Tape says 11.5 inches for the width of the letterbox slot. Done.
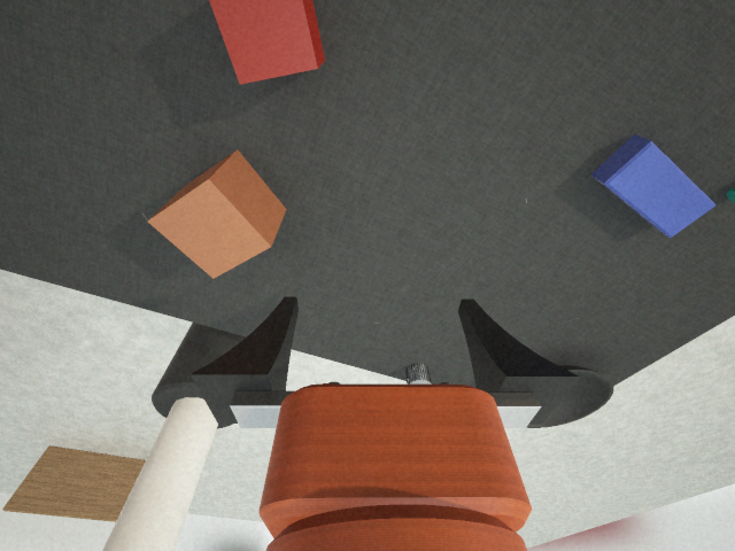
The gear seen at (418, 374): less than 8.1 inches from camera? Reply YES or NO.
NO
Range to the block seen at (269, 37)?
4.9 inches
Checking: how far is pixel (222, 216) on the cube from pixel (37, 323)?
80.6 inches
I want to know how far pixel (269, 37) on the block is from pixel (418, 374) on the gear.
10.8 inches
